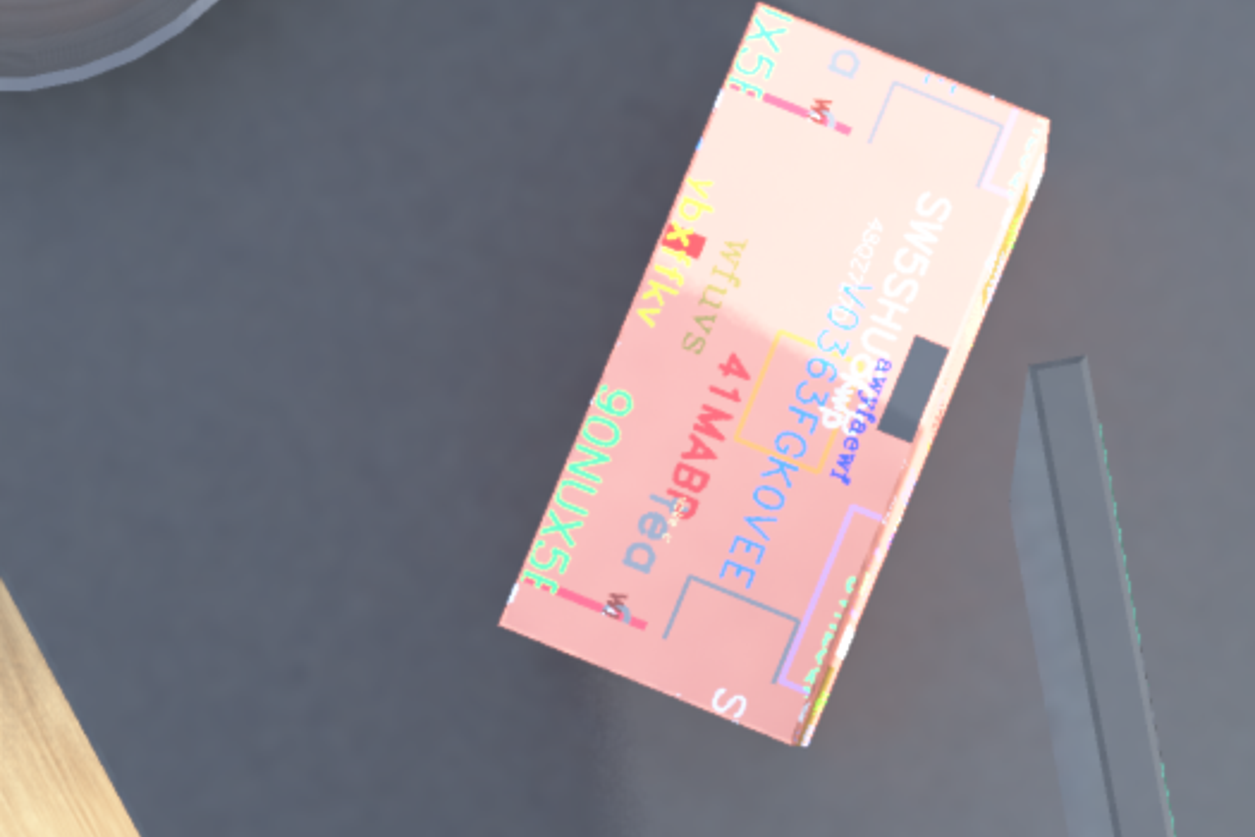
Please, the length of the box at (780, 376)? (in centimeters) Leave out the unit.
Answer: 14.2
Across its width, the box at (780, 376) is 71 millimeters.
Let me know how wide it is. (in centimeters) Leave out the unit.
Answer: 7.1
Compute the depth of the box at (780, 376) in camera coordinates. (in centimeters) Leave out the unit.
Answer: 89.9
